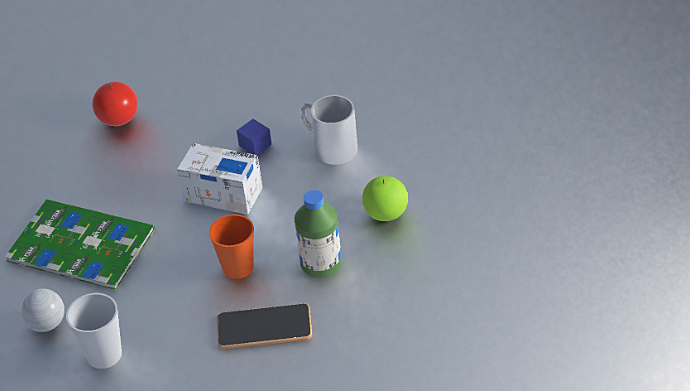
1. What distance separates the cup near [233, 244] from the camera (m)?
It's 2.36 m away.
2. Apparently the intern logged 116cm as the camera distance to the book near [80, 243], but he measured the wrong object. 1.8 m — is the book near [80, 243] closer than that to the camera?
No
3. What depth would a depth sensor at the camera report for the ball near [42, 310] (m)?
Roughly 2.24 m from the viewpoint.
